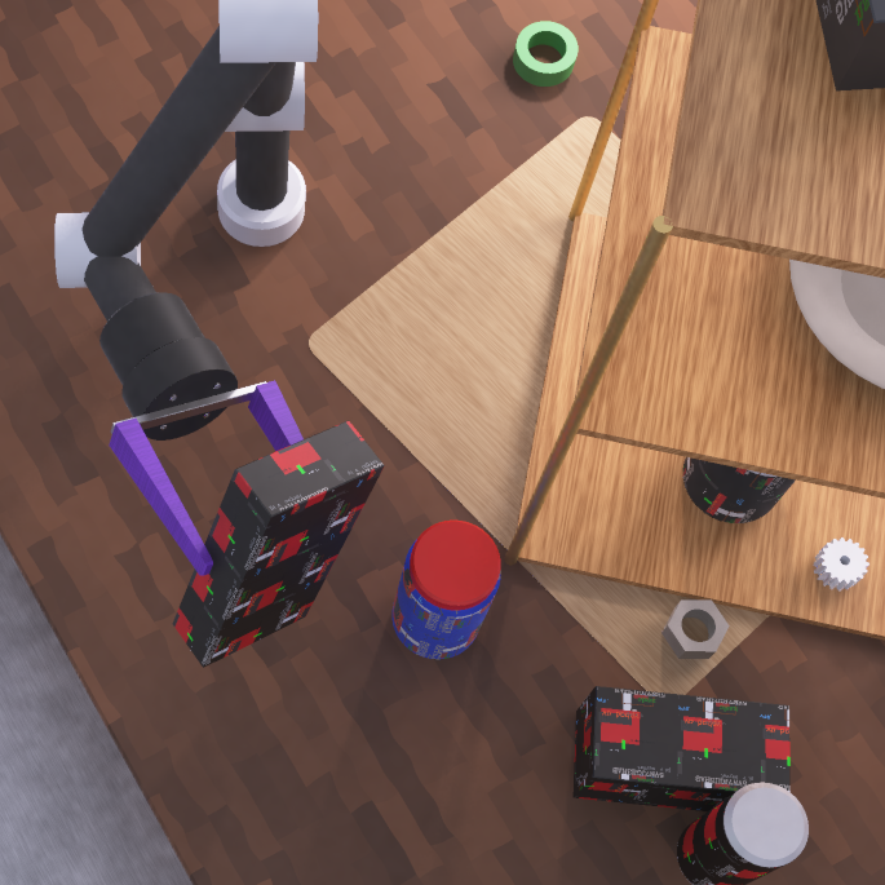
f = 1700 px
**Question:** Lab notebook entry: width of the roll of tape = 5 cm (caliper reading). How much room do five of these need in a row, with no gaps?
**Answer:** 25 cm

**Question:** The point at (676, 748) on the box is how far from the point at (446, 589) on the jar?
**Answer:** 19.2 cm

